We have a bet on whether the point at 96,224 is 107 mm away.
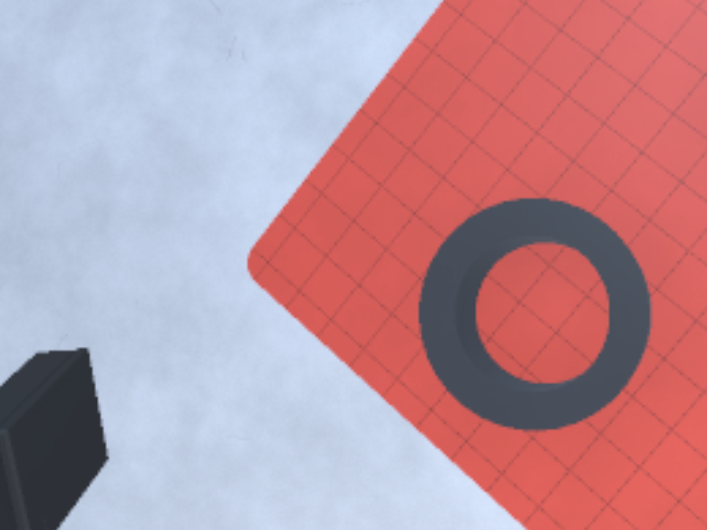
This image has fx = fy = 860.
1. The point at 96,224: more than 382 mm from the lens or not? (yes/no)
yes
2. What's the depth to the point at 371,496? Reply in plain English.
Looks like 488 mm.
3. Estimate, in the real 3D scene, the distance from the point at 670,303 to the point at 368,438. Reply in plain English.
About 183 mm apart.
